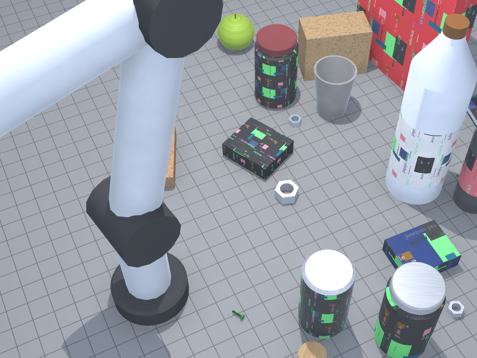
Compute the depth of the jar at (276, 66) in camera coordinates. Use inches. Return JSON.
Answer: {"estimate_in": 43.2}
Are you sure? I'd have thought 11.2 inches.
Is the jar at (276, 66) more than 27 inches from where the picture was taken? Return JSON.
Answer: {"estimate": true}
